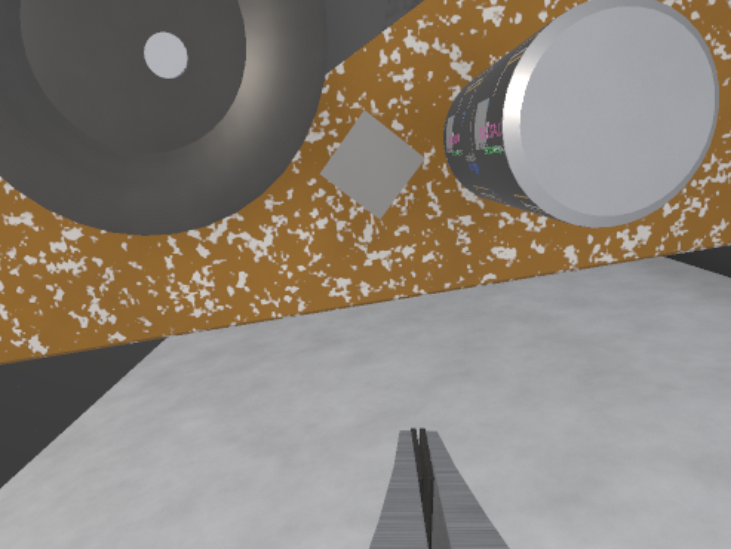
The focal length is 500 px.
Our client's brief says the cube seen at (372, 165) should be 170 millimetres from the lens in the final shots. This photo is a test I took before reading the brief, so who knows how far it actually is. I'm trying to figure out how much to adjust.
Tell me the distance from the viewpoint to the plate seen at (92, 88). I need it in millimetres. 257 millimetres
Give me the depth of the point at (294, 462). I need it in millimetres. 421 millimetres
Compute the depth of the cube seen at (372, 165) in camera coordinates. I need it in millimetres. 236 millimetres
